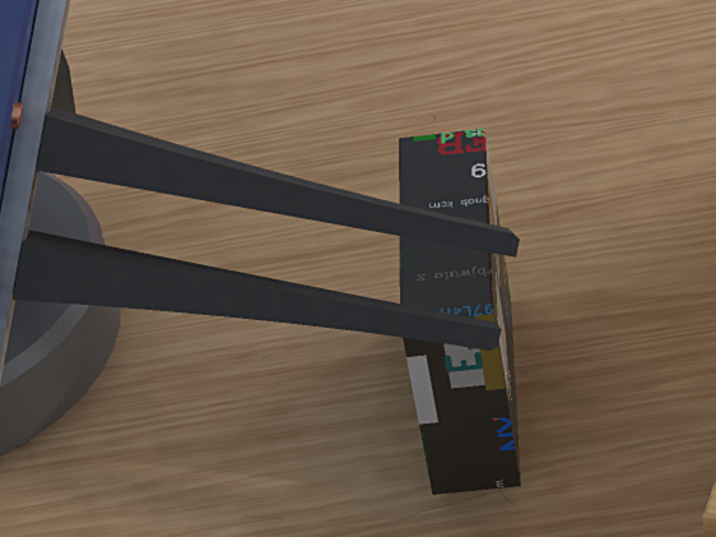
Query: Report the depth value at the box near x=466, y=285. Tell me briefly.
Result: Roughly 31.3 in from the viewpoint.
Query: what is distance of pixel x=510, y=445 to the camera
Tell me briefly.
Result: It's roughly 32.3 in from the lens.
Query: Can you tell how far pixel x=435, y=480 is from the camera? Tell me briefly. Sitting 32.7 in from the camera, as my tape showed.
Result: The camera is 32.7 in from pixel x=435, y=480.
